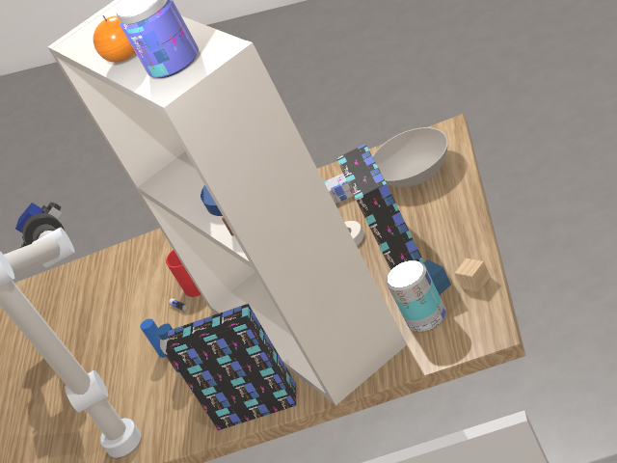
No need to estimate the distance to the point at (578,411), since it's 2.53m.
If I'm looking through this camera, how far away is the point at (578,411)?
2.53m.
